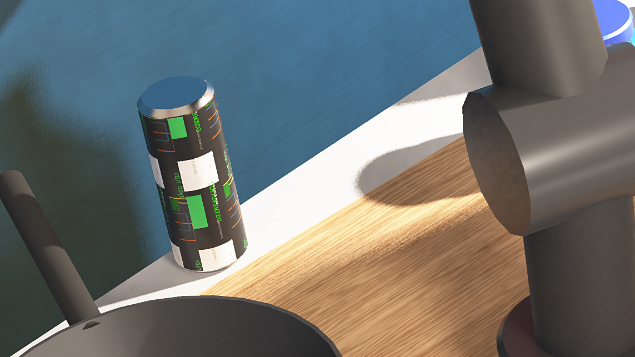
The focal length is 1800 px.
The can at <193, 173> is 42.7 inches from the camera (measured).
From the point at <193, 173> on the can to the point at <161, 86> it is 2.2 inches.
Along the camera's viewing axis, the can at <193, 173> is 42.7 inches out.
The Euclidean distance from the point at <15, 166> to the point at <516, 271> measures 17.3 inches.
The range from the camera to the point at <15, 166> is 52.8 inches.
